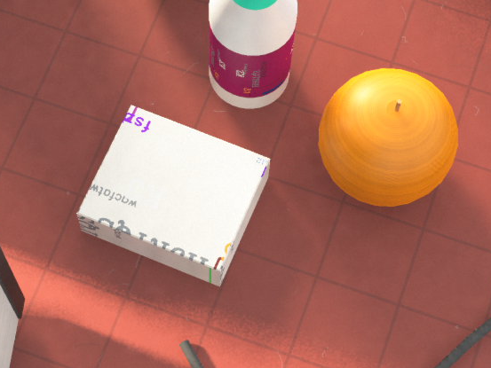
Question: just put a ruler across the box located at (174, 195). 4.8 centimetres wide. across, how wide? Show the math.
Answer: Physical size = 4.8 cm (from the question)
Answer: 4.8 cm
